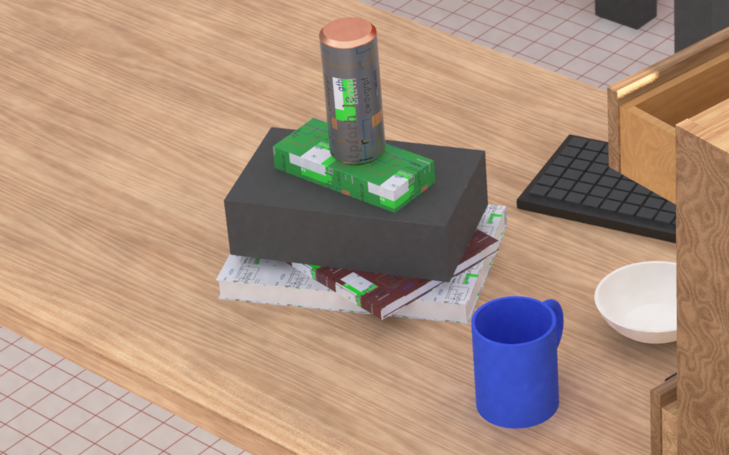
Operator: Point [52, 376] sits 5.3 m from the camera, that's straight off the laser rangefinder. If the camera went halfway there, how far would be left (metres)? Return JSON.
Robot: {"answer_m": 2.65}
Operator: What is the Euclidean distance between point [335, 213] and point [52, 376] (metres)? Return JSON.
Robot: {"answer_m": 2.09}
